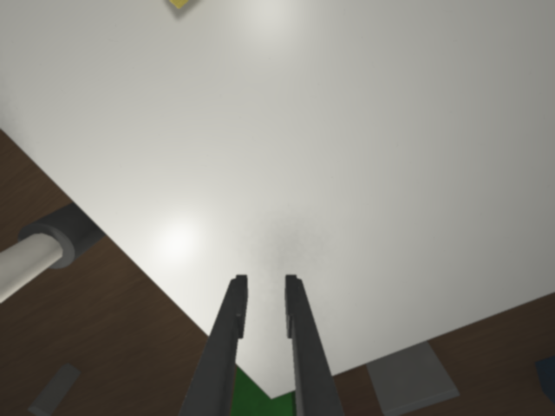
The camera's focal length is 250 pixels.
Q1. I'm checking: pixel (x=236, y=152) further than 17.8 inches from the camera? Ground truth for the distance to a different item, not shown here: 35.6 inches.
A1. no

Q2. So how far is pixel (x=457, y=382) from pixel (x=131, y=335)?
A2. 104.8 inches

